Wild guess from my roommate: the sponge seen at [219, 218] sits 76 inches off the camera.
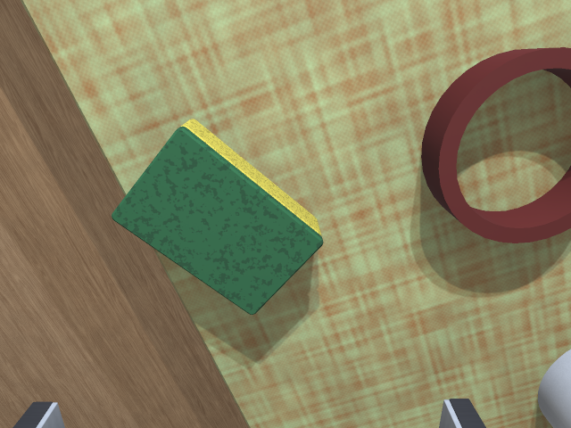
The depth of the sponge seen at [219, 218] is 7 inches.
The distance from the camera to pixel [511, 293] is 10 inches.
